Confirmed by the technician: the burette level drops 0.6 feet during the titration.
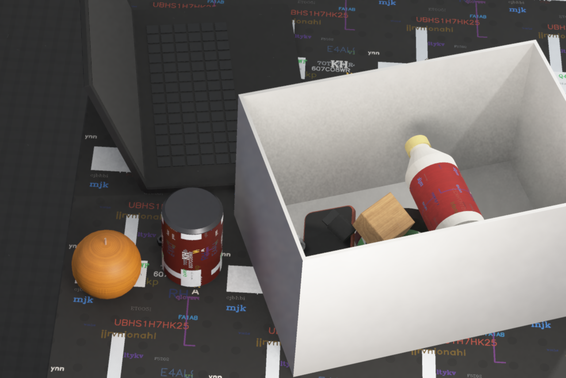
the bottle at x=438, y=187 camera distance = 6.9 feet
